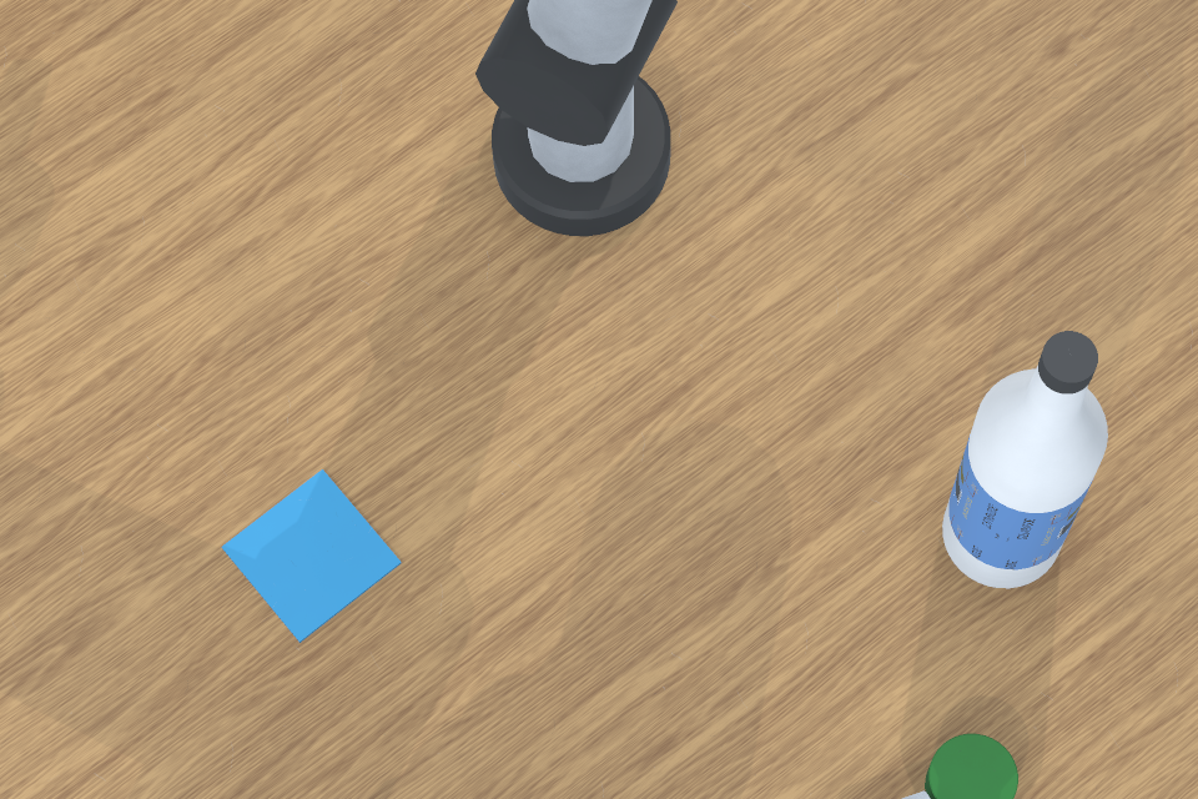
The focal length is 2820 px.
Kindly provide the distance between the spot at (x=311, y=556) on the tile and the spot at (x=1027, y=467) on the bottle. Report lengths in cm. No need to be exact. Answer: Around 47 cm
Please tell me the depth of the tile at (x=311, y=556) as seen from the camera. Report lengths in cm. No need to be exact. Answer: Around 179 cm
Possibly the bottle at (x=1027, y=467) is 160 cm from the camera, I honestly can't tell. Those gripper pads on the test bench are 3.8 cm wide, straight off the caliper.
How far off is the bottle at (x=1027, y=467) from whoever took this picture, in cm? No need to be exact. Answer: Around 159 cm
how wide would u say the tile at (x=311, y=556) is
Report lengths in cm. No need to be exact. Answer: Around 8 cm
